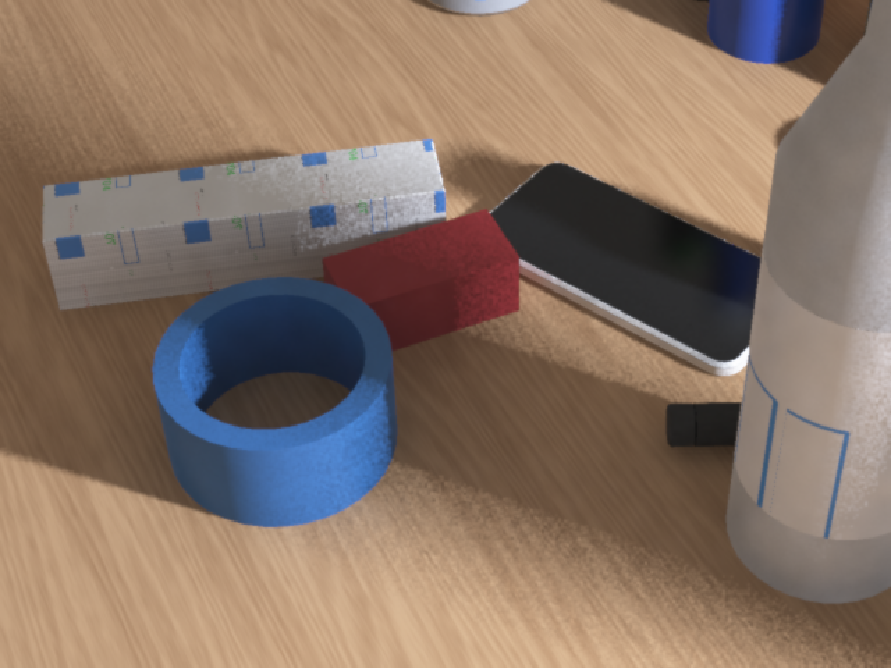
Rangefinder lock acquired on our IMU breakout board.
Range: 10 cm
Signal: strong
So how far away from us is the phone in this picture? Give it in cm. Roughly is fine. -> 81
